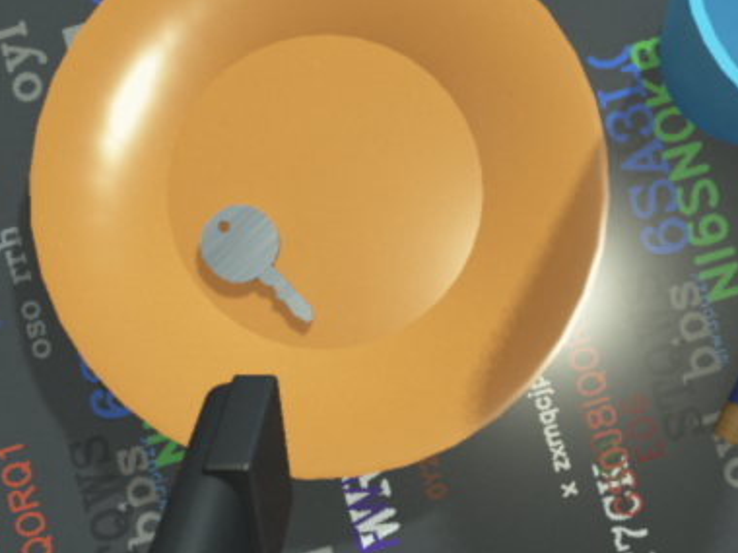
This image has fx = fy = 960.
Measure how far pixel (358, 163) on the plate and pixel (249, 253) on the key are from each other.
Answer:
4.6 centimetres
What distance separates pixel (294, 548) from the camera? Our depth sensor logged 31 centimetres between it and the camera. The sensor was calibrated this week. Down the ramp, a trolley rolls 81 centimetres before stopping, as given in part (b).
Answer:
31 centimetres
